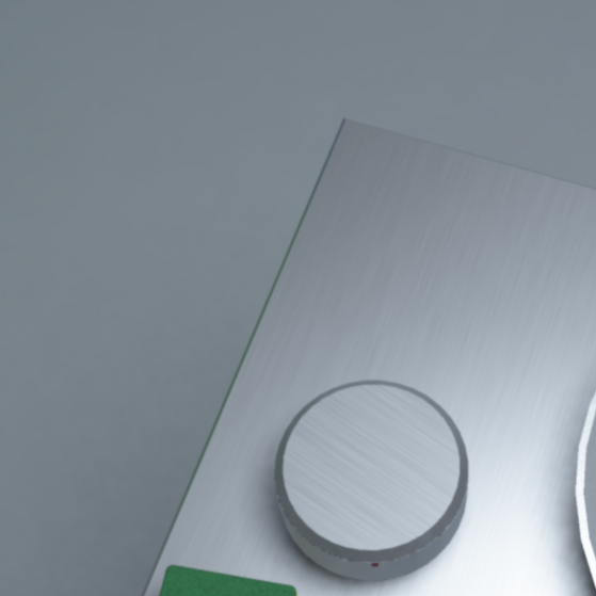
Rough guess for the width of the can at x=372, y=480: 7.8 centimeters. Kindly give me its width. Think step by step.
Depth ~ 66.4 cm
Edge pixels: (275, 480), (467, 480)
Apparent span = 467 - 275 = 192 px
Focal length ~ 1530 px
True span = depth * apparent span / focal length = 66.4 * 192 / 1530 = 8.3 cm
